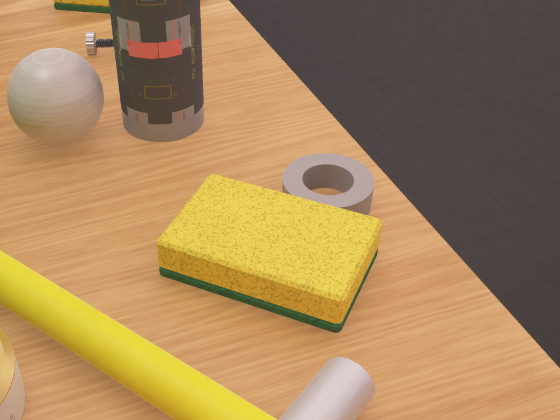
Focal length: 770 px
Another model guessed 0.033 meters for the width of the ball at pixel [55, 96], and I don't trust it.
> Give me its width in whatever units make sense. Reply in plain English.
Maybe 0.064 meters.
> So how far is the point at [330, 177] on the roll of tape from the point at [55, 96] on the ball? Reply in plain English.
~0.187 meters
